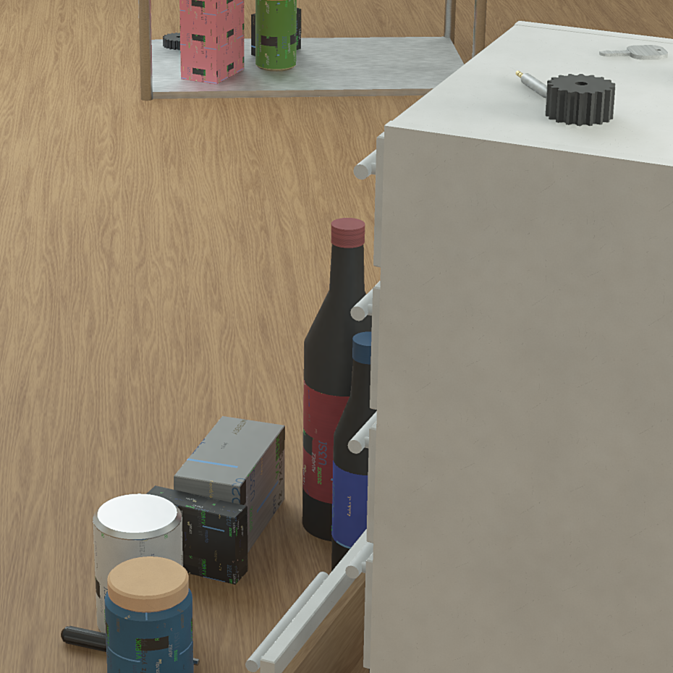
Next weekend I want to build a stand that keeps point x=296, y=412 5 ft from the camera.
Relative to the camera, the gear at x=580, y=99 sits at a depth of 4.1 ft.
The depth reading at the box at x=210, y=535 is 5.7 ft.
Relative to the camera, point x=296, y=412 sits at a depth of 6.8 ft.
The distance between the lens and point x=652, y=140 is 4 ft.
